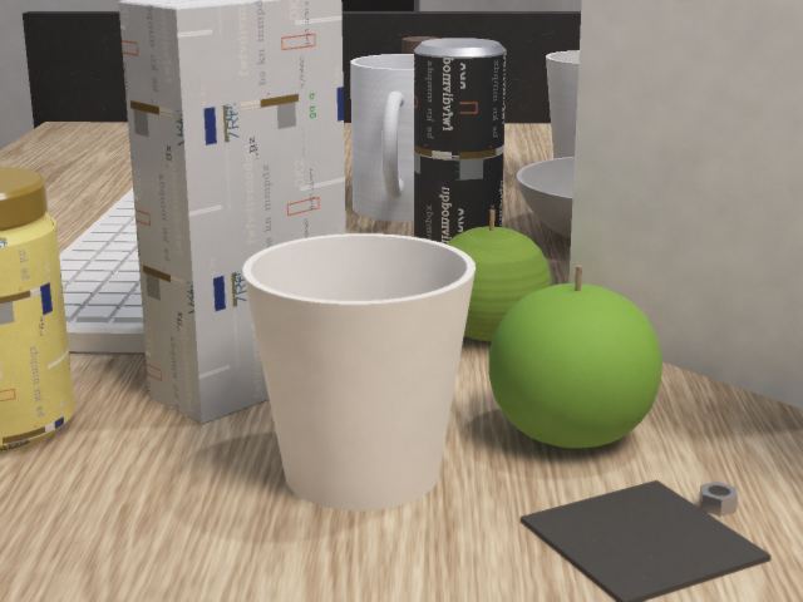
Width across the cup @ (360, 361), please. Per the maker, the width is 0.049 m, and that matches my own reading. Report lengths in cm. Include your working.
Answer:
Actual span = 4.9 cm (from the question)
There's nothing to calculate: the width is 4.9 cm.
